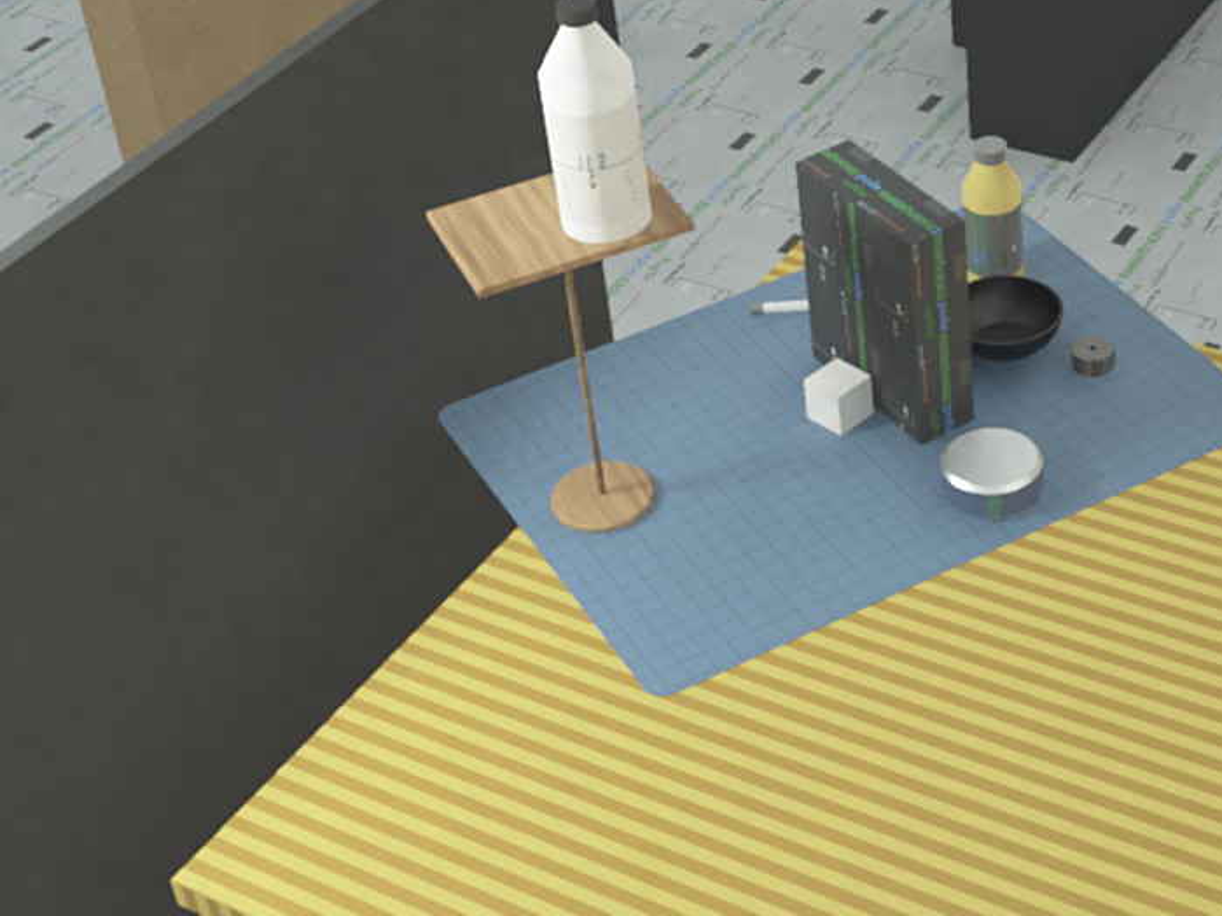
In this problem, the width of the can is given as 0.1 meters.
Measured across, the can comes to 0.1 meters.
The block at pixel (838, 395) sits 2.55 meters from the camera.
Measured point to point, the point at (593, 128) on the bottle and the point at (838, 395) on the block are 0.48 meters apart.
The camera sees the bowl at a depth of 2.72 meters.
